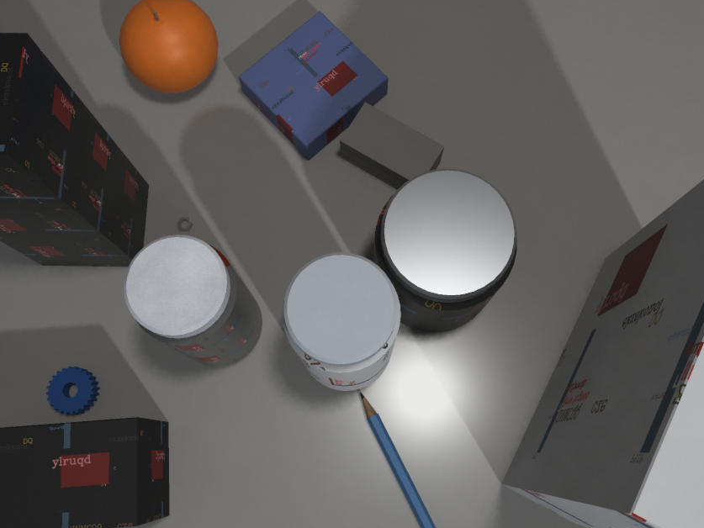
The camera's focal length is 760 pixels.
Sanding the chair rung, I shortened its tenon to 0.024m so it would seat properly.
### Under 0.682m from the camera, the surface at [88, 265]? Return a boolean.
true

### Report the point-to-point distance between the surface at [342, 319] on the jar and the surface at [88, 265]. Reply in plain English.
Between the surface at [342, 319] on the jar and the surface at [88, 265], the distance is 0.253m.

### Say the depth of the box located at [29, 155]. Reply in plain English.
The box located at [29, 155] has a depth from the camera of 0.378m.

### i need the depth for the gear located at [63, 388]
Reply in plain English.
The z-distance from the camera to the gear located at [63, 388] is 0.537m.

